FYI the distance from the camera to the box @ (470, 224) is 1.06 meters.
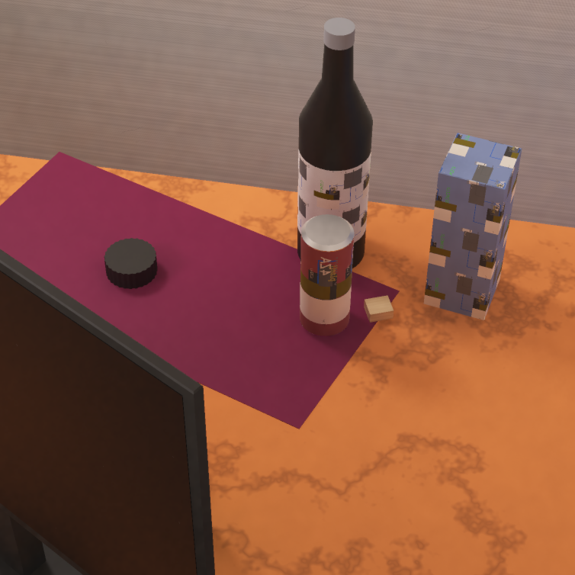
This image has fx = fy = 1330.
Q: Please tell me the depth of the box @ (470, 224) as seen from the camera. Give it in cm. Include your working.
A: Distance = 106.0 cm (your figure)
So the depth is 106.0 cm.
